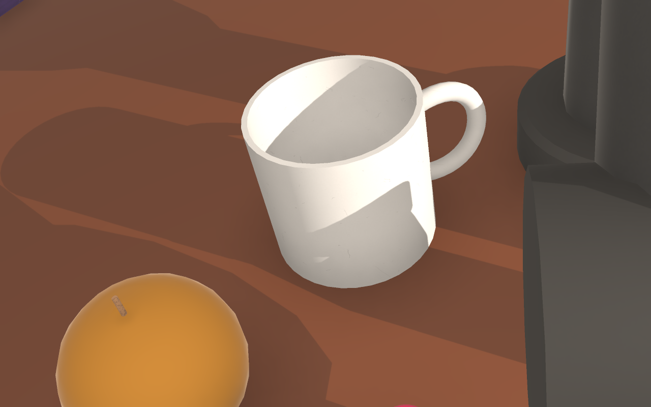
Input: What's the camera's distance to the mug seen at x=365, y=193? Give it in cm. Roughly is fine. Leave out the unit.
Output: 33
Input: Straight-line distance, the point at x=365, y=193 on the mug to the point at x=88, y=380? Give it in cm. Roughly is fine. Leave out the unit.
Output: 14
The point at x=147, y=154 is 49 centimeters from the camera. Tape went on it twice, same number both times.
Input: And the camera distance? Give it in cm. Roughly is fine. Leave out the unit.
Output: 49
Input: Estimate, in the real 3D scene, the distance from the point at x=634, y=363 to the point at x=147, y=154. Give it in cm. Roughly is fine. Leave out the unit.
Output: 40
